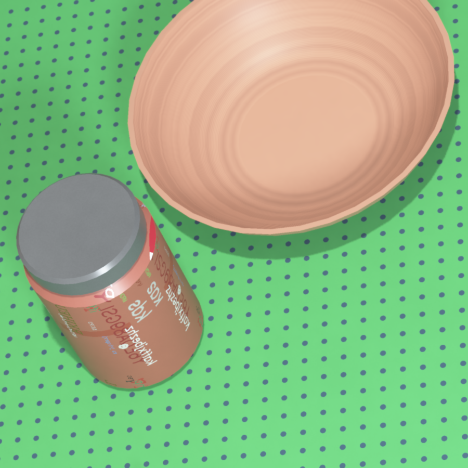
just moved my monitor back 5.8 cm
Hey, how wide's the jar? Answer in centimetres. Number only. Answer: 6.8
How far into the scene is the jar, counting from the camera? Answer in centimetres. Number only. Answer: 106.8
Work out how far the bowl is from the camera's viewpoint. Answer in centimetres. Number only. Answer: 121.7
